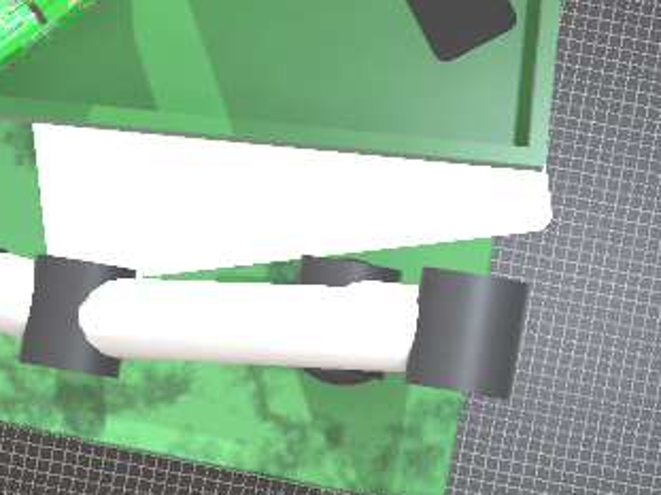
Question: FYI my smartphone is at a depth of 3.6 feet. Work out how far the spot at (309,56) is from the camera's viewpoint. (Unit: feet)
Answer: 10.3

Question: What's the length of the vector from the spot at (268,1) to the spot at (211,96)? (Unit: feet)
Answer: 0.3

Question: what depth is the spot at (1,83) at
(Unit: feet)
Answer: 10.3

